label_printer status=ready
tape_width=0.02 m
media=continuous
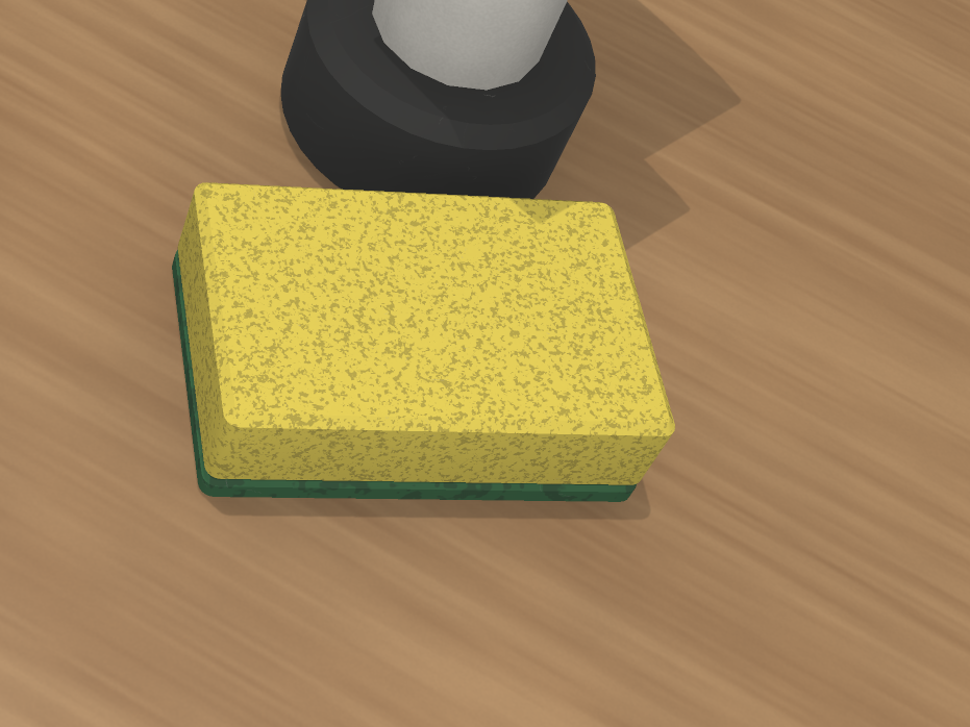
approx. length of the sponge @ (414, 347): 0.1 m
